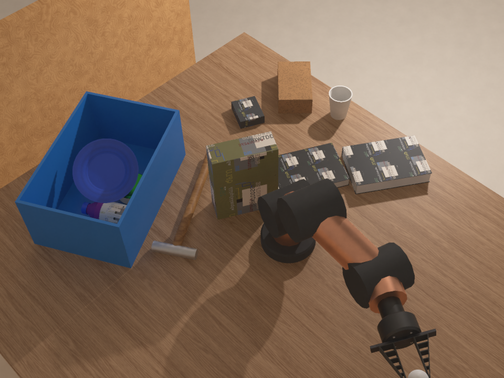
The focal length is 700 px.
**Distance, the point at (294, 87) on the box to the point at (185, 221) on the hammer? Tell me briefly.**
Close to 0.53 m.

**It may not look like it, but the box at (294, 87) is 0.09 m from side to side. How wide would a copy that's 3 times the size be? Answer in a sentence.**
That comes to 0.27 m.

